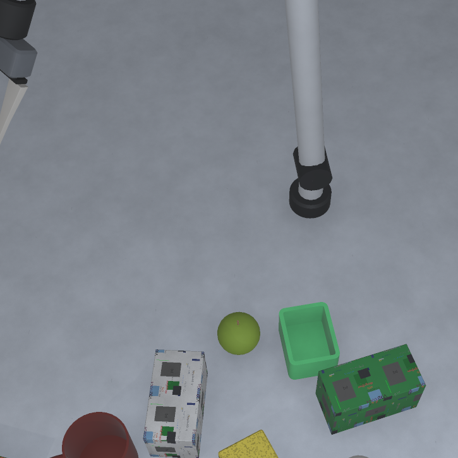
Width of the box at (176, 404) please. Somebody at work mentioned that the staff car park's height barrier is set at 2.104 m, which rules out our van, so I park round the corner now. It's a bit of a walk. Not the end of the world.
Around 0.072 m across.
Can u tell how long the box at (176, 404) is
Somewhere around 0.142 m.
